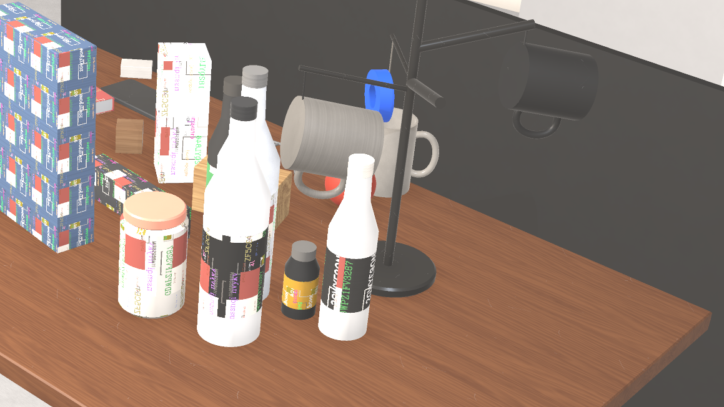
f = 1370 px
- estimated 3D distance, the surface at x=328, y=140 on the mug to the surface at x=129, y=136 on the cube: 0.49 metres
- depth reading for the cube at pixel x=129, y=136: 2.03 metres
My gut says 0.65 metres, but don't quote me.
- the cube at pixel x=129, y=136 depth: 2.03 metres
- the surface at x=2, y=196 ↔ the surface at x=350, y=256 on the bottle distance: 0.53 metres
